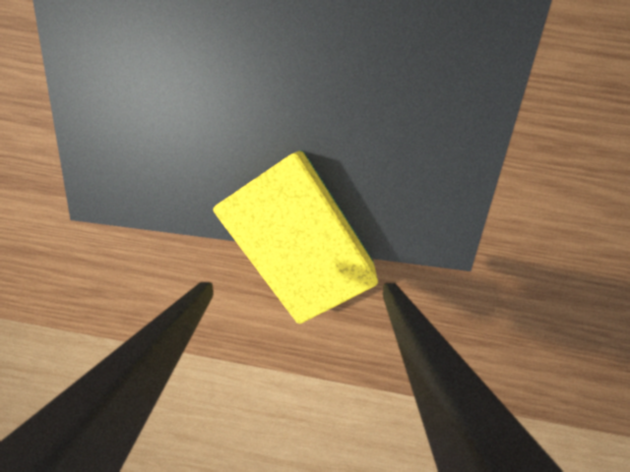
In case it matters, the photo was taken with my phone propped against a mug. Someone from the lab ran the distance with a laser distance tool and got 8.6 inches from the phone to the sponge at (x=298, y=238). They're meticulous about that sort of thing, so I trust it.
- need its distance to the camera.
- 8.6 inches
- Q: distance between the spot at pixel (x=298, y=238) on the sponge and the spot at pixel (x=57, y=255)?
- 9.3 inches
